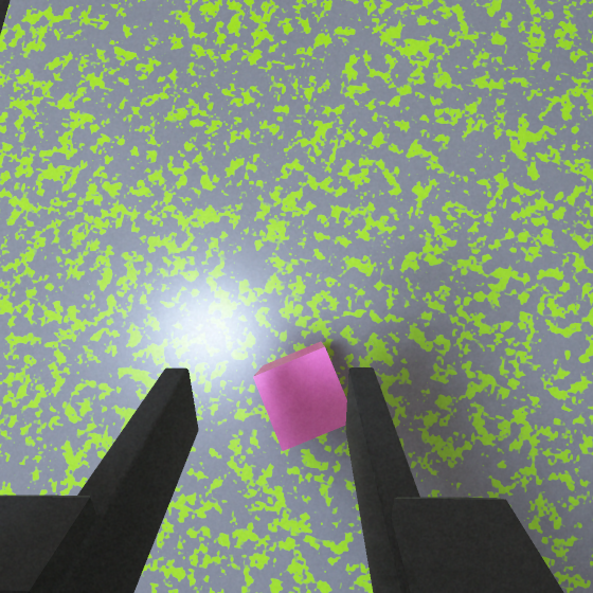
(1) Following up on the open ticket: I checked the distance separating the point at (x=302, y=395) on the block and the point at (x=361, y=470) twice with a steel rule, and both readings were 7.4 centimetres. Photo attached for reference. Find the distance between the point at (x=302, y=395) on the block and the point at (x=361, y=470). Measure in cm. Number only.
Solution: 7.4
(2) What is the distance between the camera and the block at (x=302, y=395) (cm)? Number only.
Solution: 13.3
